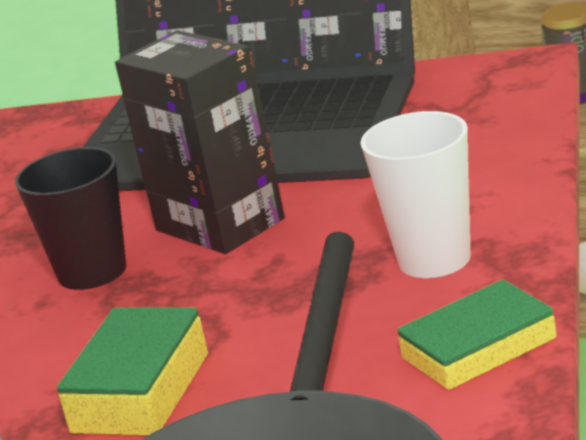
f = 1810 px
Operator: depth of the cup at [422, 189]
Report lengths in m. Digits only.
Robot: 1.35
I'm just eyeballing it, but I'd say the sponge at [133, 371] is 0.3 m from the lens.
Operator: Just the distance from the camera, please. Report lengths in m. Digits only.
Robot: 1.27
